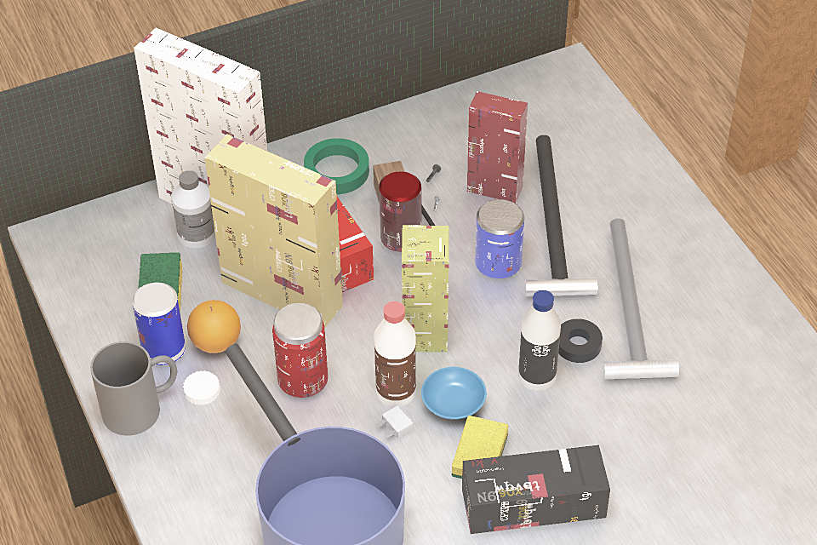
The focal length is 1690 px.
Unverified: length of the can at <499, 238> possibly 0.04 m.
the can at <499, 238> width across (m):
0.07
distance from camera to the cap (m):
2.5
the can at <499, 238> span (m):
0.12
